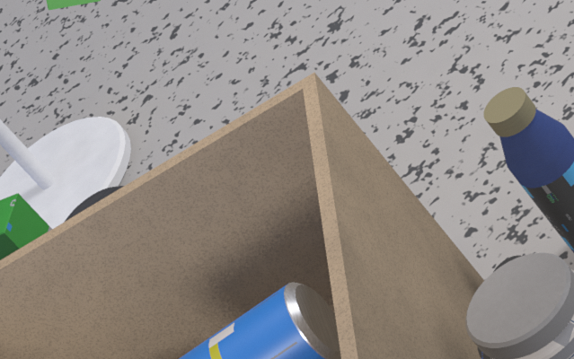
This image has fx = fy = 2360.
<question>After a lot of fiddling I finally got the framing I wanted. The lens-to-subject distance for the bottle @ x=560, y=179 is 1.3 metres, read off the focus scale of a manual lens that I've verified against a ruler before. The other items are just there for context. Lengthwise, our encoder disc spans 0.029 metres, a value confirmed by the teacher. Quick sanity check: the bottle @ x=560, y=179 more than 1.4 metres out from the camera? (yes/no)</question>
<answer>no</answer>
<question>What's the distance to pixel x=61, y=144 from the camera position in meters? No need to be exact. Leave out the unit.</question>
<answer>1.8</answer>
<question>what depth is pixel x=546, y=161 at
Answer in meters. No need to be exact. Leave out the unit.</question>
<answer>1.3</answer>
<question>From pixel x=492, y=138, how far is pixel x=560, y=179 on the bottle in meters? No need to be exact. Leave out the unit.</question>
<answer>0.2</answer>
